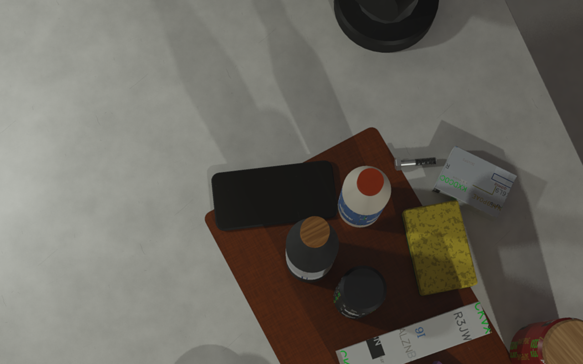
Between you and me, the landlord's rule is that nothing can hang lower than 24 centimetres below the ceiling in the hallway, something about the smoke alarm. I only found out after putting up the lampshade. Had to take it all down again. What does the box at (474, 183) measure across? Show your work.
Distance from the camera ≈ 105.7 cm
Edges: (442, 168), (505, 199)
Apparent size = √((505 − 442)² + (199 − 168)²) = 70 px
Focal length ≈ 820 px
Actual size = distance from the camera × apparent size / focal length = 105.7 × 70 / 820 = 9.0 cm
